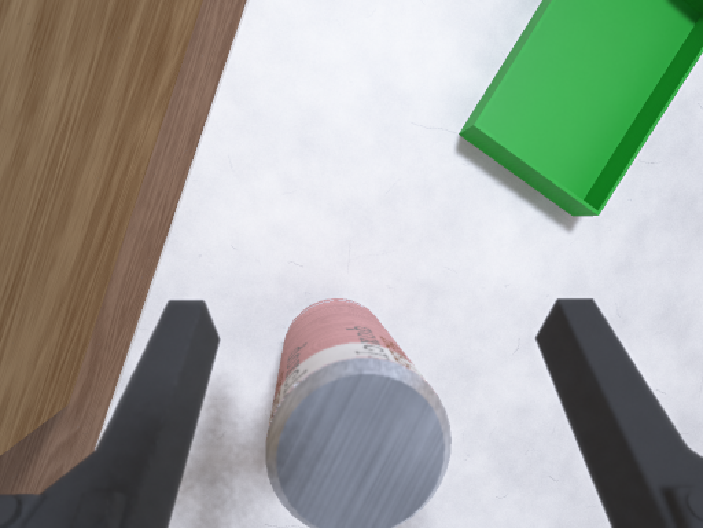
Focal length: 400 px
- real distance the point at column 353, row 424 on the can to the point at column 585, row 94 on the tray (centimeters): 25.4
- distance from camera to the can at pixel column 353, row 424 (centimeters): 13.3
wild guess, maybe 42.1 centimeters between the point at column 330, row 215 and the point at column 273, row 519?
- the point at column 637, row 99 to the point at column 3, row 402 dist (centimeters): 93.9
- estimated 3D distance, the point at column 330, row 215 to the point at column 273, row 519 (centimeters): 20.3
